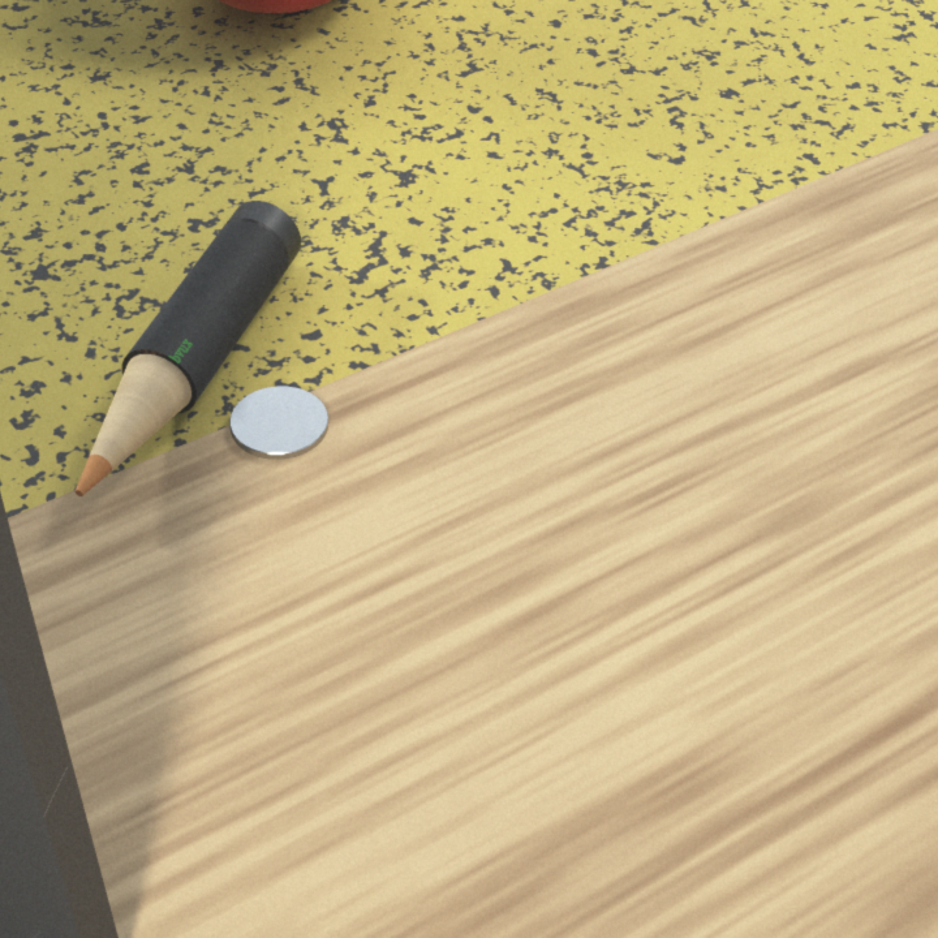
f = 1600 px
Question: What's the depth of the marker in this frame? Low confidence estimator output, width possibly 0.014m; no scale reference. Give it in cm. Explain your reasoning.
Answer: Actual span: about 1.7 cm
Opposite edges: (148, 328), (212, 376)
Span in pixels = sqrt((212 - 148)^2 + (376 - 328)^2) = 80 px
Depth = focal length * actual span / span in pixels = 1600 * 1.7 / 80 = 34.0 cm
